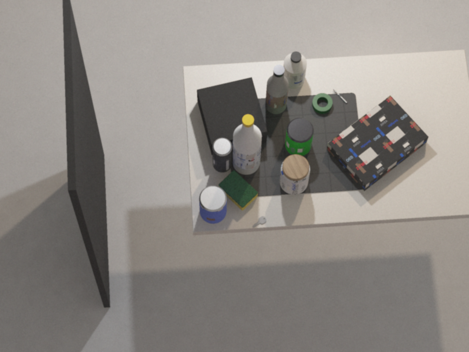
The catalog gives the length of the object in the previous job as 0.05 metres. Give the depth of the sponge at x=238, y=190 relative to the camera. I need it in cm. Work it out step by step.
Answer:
Real size ≈ 9.9 cm
Edges: (225, 177), (250, 202)
Size in the image = √((250 - 225)² + (202 - 177)²) = 35 px
Focal length ≈ 1380 px
Distance from the camera = focal length × real size / size in the image = 1380 × 9.9 / 35 = 390.3 cm
